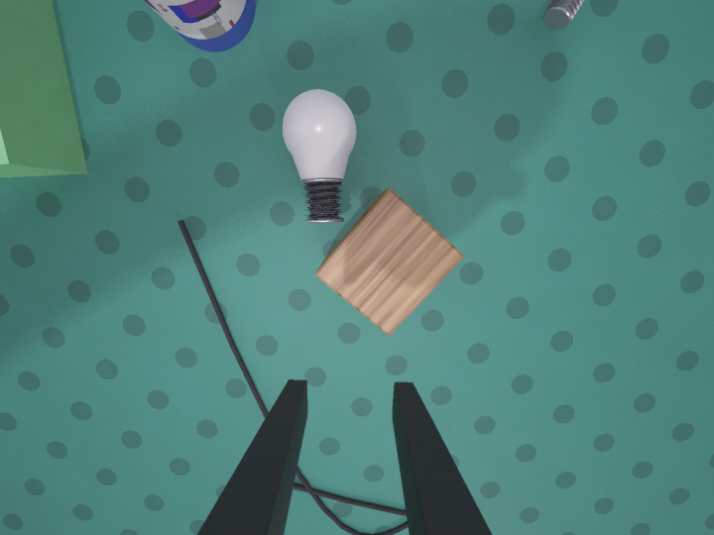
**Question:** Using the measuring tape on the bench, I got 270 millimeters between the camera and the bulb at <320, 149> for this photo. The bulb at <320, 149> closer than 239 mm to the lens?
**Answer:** no

